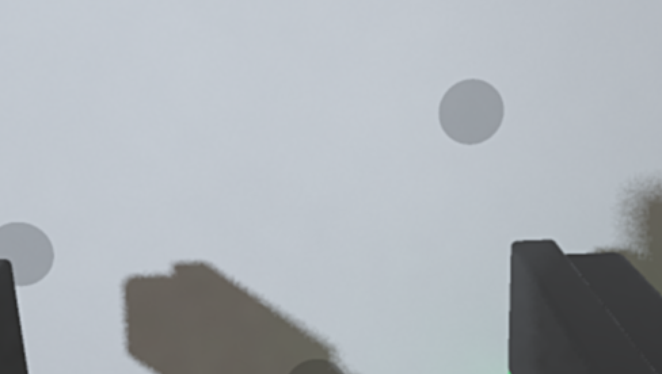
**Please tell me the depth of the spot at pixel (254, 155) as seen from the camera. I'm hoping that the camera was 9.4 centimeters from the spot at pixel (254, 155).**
13.1 centimeters

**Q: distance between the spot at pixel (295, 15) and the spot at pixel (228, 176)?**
3 centimeters

